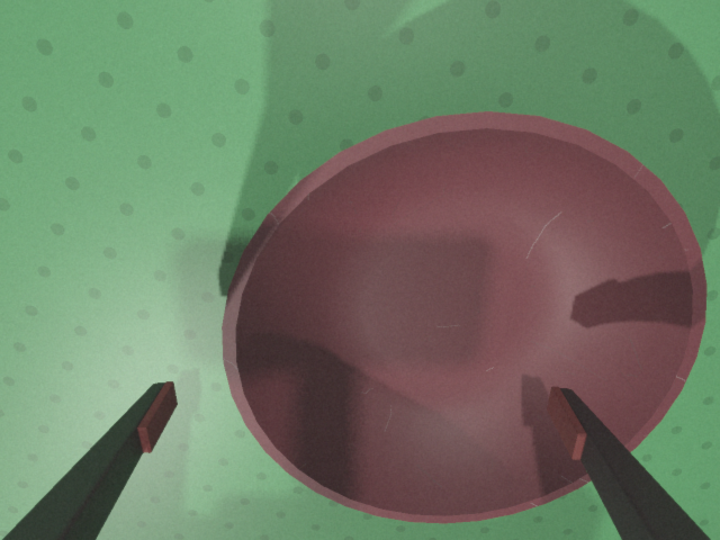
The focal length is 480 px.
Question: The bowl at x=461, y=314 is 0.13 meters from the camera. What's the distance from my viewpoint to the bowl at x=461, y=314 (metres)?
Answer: From what you told me, 0.13 meters.

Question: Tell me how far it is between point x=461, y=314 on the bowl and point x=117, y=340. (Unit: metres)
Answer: Straight line: 0.097 meters.

